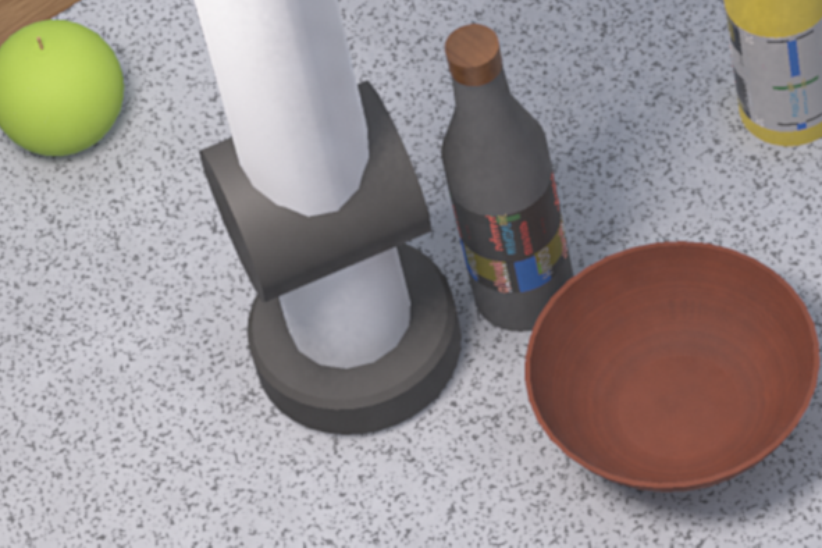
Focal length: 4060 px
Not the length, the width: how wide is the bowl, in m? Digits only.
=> 0.16
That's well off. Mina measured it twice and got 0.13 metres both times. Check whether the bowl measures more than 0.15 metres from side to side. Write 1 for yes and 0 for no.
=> 0
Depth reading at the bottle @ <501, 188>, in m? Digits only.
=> 1.79
